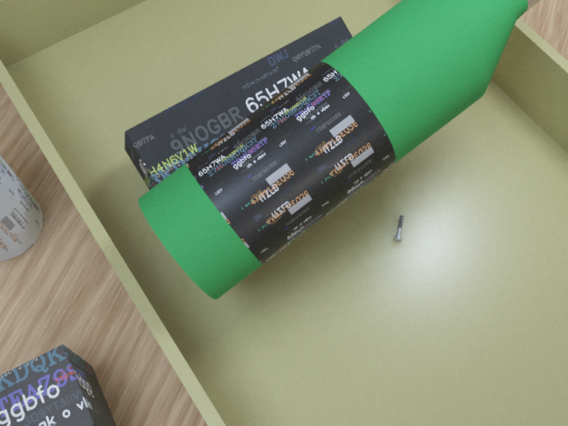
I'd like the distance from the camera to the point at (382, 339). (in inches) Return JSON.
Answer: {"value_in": 19}
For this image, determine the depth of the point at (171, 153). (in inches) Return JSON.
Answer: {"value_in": 18.1}
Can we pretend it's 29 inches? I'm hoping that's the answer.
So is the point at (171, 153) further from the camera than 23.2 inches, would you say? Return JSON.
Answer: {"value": false}
